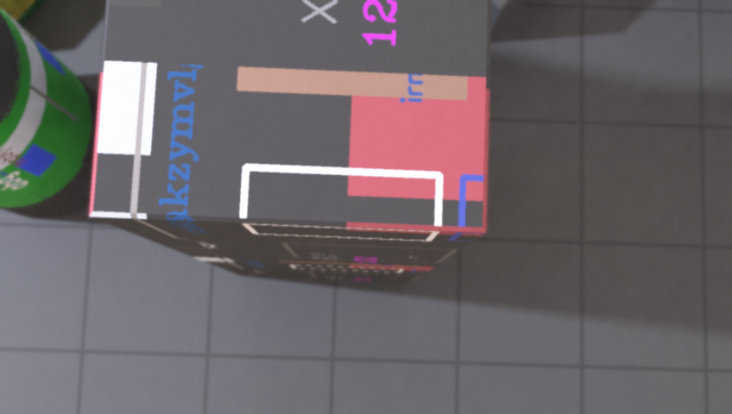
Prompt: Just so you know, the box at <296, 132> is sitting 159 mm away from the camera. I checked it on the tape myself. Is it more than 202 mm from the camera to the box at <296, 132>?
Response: No.

